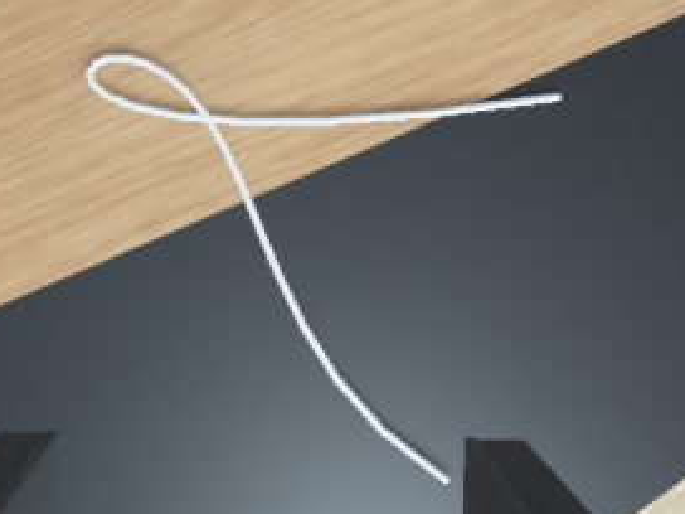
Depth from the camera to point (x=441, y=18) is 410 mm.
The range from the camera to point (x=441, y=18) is 410 mm.
